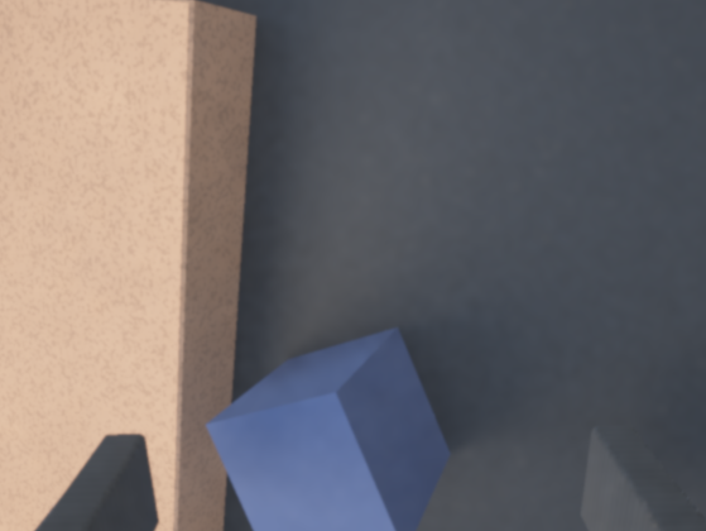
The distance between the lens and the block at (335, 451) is 11 cm.
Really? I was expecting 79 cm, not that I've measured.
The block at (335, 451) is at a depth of 11 cm.
